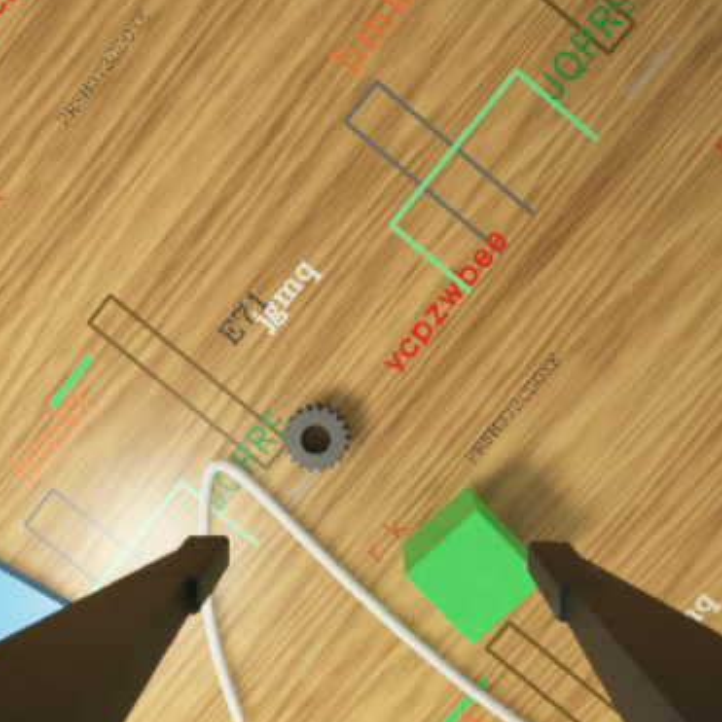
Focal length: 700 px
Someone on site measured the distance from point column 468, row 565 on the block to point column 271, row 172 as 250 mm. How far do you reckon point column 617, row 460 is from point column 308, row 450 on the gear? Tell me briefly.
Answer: Straight line: 185 mm.
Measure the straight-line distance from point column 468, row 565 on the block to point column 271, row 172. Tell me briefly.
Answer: Using the given value, 250 mm.
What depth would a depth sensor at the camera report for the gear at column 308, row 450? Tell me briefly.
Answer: The camera is 411 mm from the gear at column 308, row 450.
